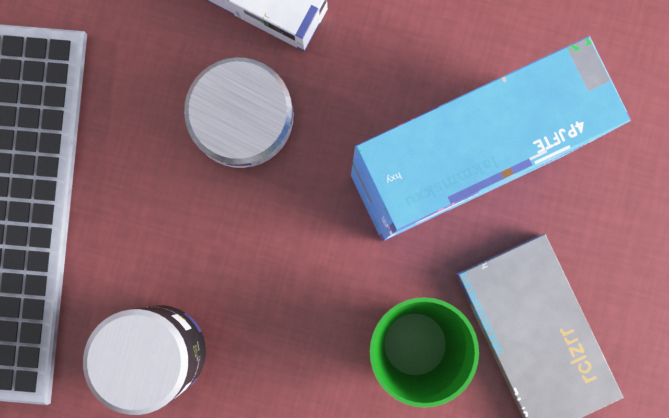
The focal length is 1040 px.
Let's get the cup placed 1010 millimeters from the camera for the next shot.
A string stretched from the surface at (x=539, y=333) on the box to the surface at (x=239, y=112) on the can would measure 293 millimeters.
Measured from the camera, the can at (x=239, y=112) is 812 millimeters away.
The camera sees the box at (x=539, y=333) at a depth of 815 millimeters.
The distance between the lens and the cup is 830 millimeters.
